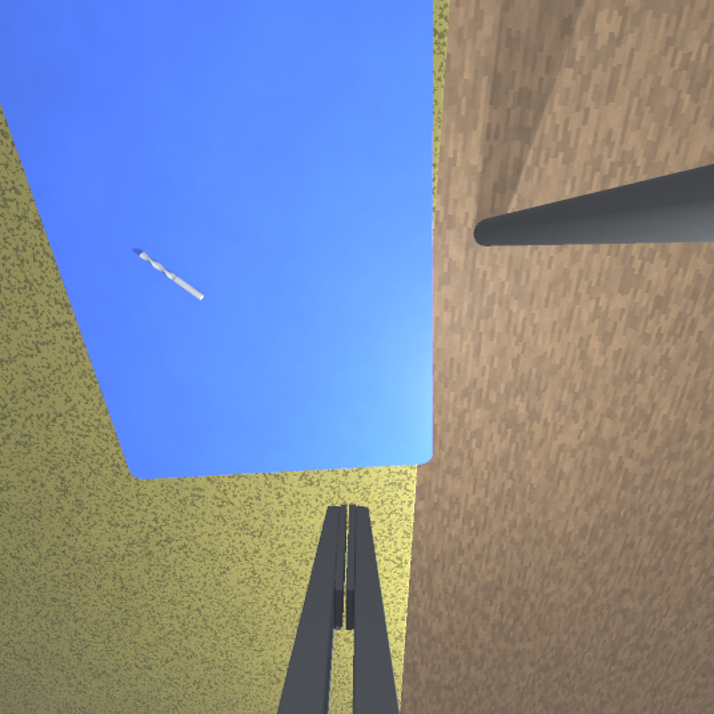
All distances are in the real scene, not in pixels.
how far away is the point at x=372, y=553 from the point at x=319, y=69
About 0.307 metres

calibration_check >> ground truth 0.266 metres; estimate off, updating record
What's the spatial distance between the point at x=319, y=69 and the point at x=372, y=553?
0.266 metres

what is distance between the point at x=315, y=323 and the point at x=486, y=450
About 1.166 metres

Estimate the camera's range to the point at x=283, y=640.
About 0.379 metres

